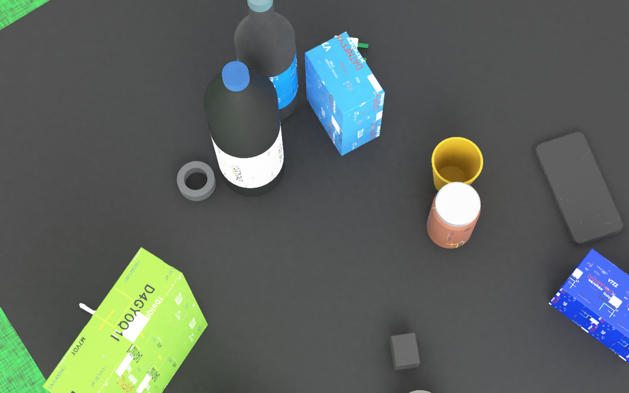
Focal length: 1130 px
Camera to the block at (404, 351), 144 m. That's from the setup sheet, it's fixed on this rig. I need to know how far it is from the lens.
I think there's been a mix-up: it looks like 144 centimetres, not 144 m.
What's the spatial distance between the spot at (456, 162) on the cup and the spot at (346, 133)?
16 centimetres
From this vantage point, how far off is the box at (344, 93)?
142 centimetres
